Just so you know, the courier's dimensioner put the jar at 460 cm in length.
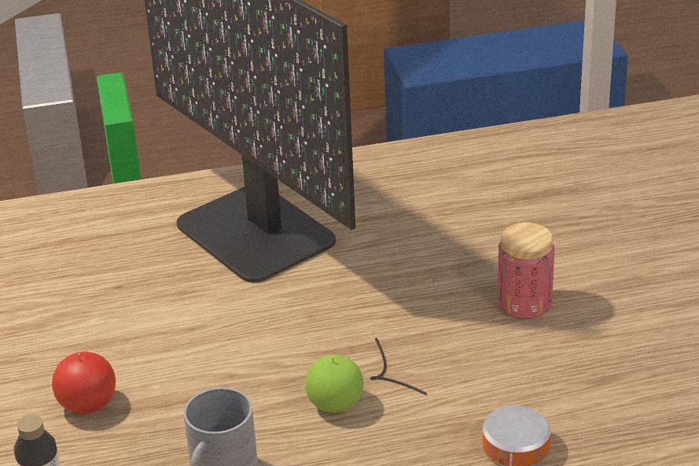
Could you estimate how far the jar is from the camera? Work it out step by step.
460 cm can't be right, so I'll go by the picture.
Real size ≈ 13.4 cm
Endpoints: (523, 318), (527, 223)
Size in pixels = √((527 − 523)² + (318 − 223)²) = 95 px
Focal length ≈ 1460 px
Distance = focal length × real size ÷ size in pixels = 1460 × 13.4 ÷ 95 = 205.9 cm
